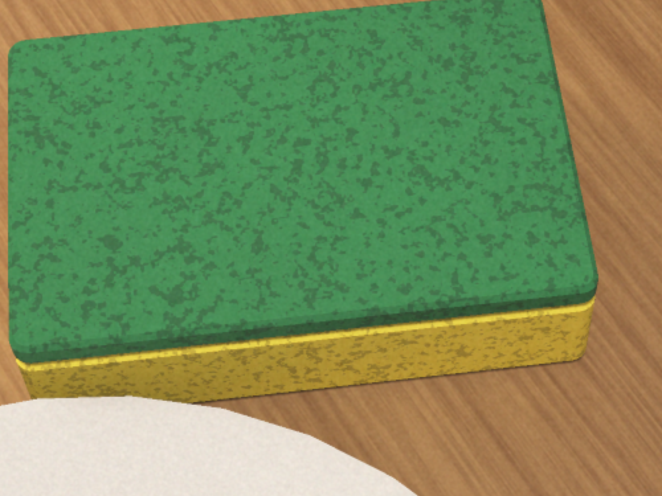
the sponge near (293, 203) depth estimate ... 14 inches
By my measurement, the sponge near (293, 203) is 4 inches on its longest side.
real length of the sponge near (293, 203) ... 4 inches
